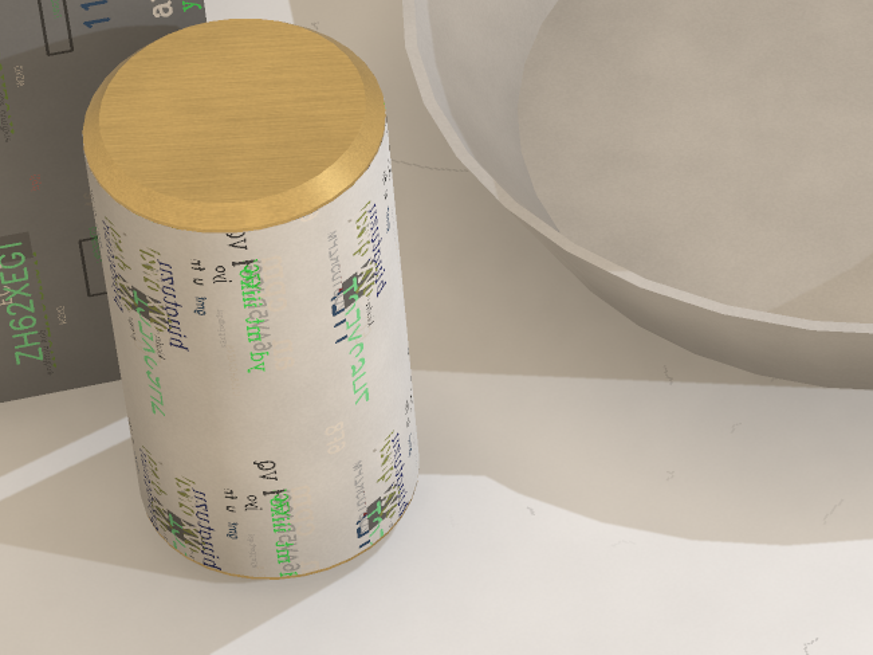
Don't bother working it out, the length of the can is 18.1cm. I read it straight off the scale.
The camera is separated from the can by 121.4cm.
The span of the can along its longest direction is 18.1cm.
